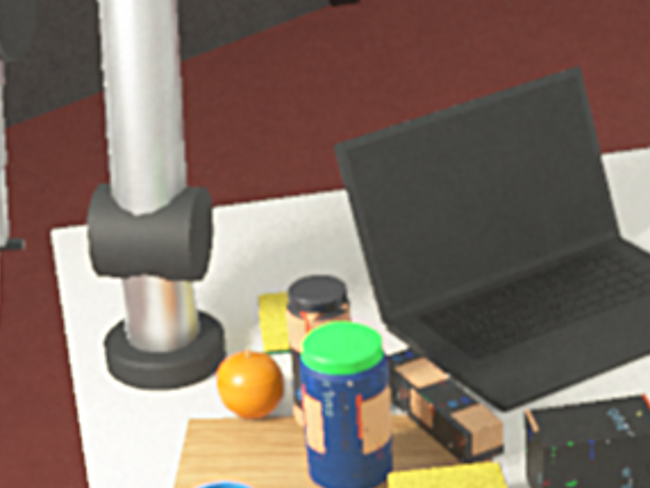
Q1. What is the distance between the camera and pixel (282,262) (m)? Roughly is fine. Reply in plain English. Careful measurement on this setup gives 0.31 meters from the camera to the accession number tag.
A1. Somewhere near 2.4 meters.

